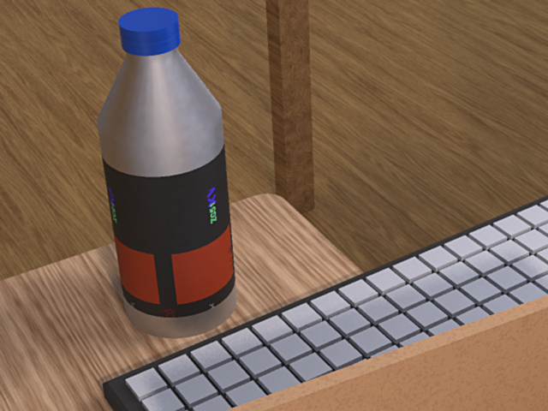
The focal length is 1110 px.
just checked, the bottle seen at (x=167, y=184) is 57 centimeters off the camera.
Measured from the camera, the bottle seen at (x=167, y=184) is 57 centimeters away.
